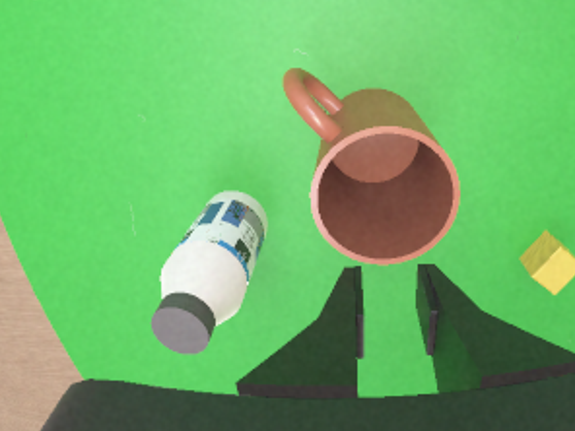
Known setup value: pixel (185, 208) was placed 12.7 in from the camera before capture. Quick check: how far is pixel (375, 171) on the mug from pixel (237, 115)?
~3.9 in

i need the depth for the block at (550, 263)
~10.7 in

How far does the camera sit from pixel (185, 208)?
12.7 in

